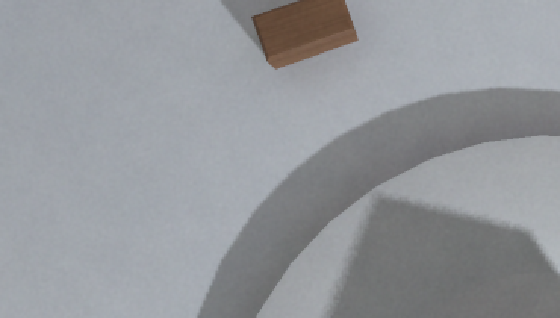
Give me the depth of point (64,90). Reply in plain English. It's 27.3 cm away.
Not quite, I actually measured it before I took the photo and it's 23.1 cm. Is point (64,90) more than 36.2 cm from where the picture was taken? no
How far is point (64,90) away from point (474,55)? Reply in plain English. It comes to 14 cm.
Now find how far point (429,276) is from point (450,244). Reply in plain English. I get 1.3 cm.
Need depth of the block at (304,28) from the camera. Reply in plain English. It's 20 cm away.
